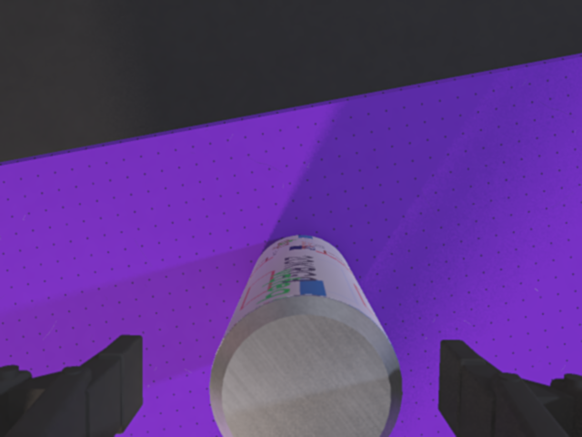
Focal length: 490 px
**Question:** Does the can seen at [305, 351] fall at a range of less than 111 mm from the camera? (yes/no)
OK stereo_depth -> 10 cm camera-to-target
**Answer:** yes

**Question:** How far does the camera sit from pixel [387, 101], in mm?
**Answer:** 197

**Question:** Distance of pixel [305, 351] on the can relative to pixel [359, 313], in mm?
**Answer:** 14

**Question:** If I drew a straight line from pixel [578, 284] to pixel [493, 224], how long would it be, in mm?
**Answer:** 44

